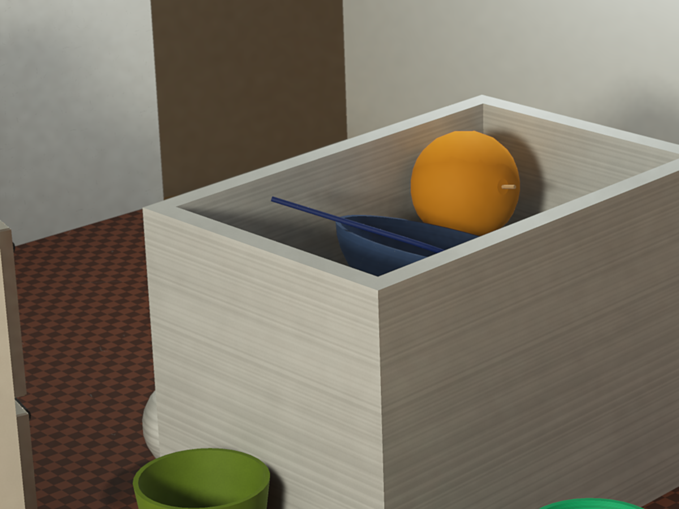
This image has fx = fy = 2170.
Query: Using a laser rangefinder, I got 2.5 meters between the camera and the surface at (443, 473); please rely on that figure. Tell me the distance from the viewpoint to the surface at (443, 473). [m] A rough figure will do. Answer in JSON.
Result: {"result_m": 2.5}
